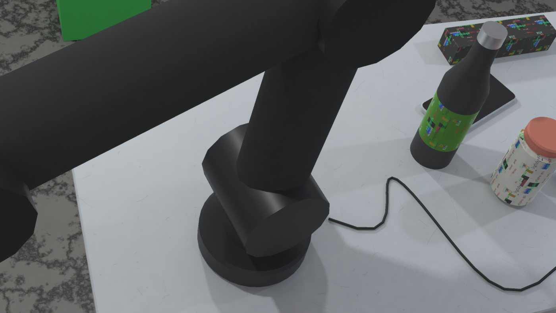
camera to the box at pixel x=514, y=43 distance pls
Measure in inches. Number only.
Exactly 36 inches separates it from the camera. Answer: 36
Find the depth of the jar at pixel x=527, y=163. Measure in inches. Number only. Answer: 28.7
